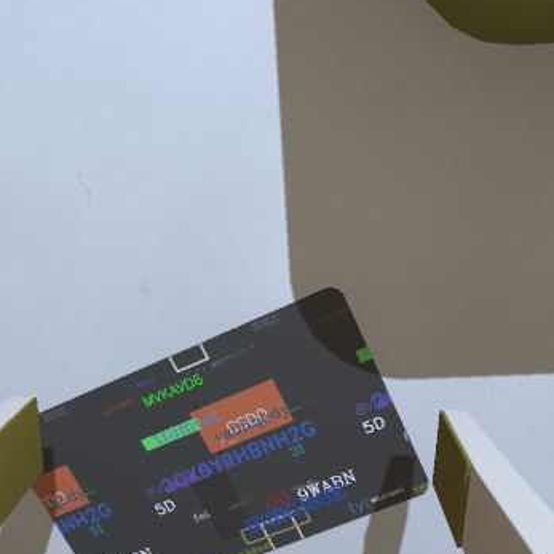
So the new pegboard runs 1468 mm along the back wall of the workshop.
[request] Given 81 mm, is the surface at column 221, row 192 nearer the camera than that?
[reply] Nope.
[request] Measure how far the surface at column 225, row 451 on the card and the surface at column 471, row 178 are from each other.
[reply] 80 mm.
